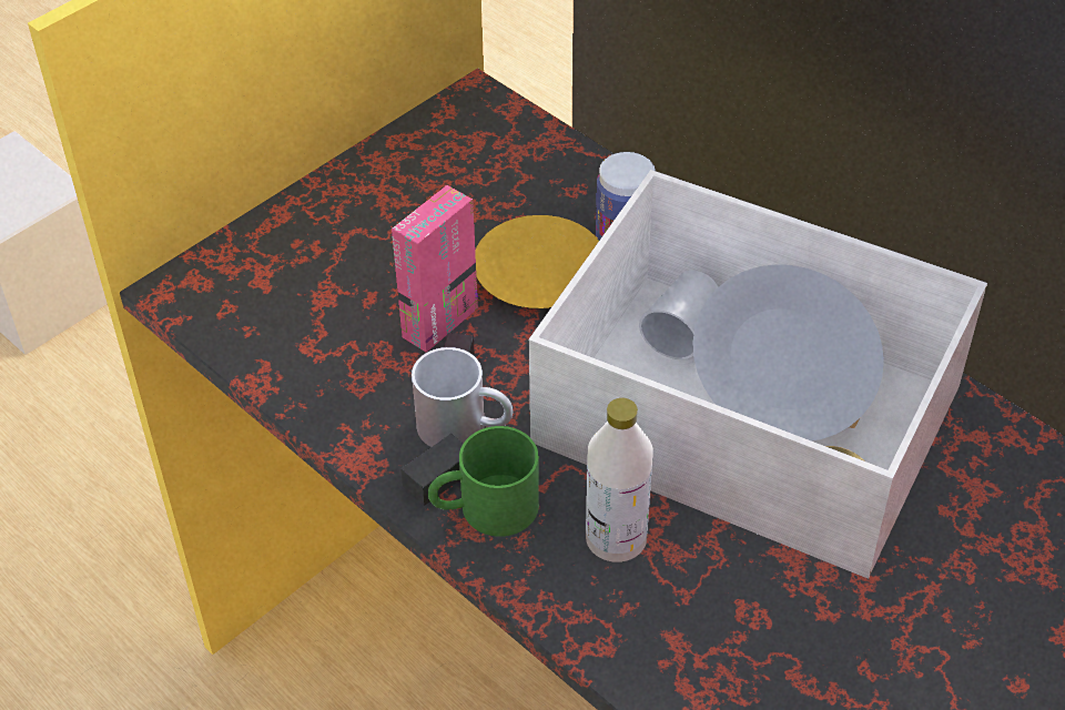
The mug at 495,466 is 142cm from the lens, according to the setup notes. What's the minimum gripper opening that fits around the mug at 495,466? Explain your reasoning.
Depth ≈ 142.0 cm, as given
Opposite edges: (459, 458), (538, 503)
Apparent size = √((538 − 459)² + (503 − 458)²) = 91 px
Focal length ≈ 1670 px
Real size = depth × apparent size / focal length = 142.0 × 91 / 1670 = 7.7 cm
